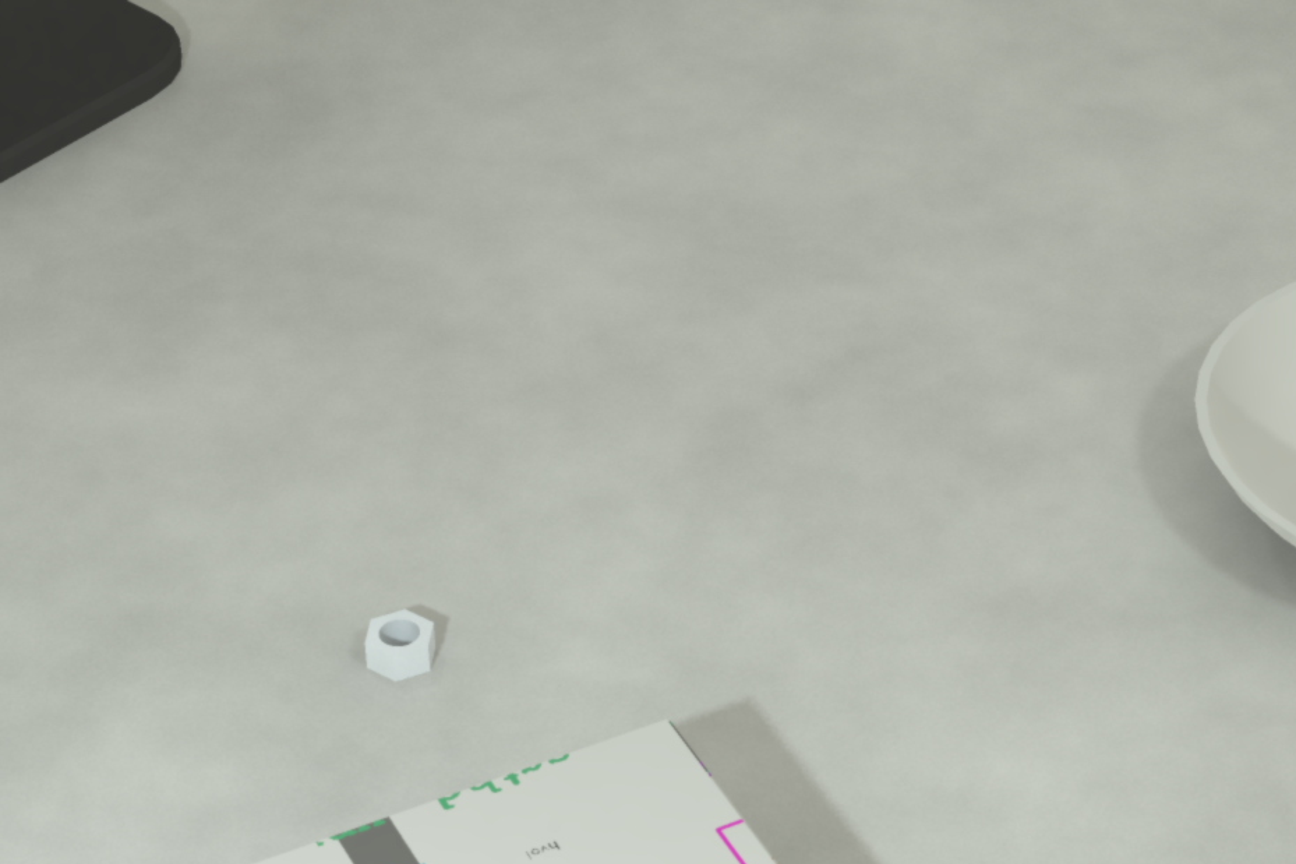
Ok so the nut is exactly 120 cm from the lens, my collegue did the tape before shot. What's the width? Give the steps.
Distance = 120.0 cm (given)
Endpoints: (366, 645), (434, 645)
Size in the image = 434 - 366 = 68 px
Focal length ≈ 3870 px
True size = distance * size in the image / focal length = 120.0 * 68 / 3870 = 2.1 cm
